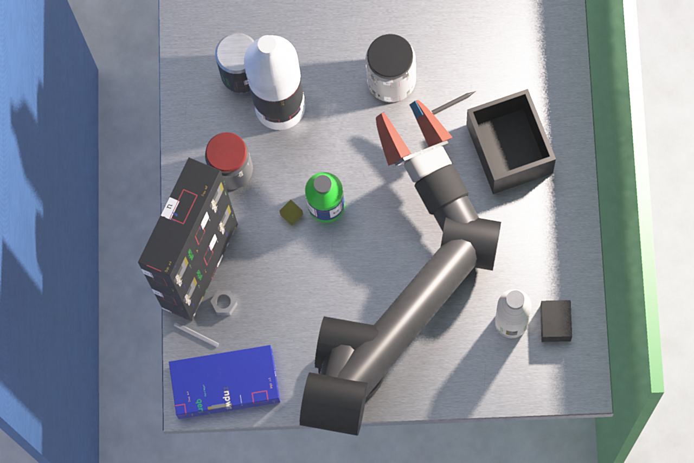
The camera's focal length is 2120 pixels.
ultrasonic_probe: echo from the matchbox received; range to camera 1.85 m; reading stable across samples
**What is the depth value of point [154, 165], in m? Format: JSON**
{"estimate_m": 4.52}

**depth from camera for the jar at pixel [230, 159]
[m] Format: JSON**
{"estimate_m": 3.57}

